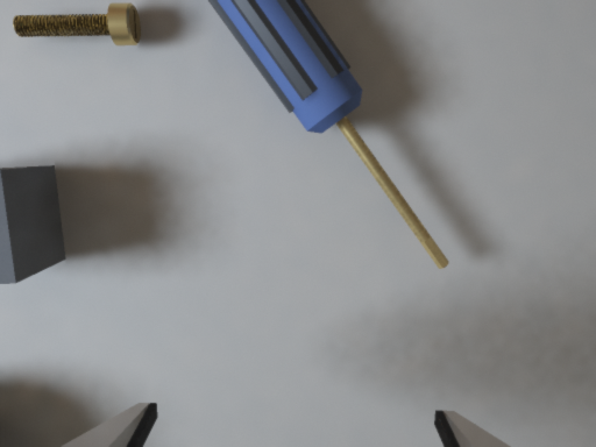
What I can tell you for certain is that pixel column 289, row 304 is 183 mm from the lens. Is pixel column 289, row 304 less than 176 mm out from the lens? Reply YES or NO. NO
